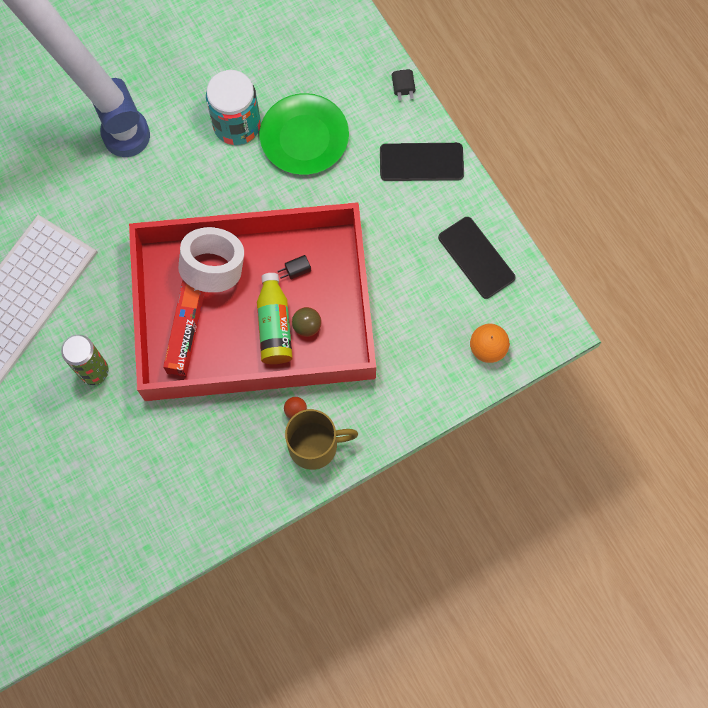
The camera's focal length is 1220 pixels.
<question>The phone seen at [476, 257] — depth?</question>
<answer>7.1 feet</answer>
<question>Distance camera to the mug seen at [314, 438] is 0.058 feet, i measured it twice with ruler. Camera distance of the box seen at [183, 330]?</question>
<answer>6.8 feet</answer>
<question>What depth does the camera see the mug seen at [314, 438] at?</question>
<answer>It looks closer to 6.8 feet, so I'd double-check that 0.058 feet.</answer>
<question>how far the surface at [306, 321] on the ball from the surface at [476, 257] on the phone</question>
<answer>1.1 feet</answer>
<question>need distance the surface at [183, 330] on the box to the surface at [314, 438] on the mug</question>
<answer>1 foot</answer>
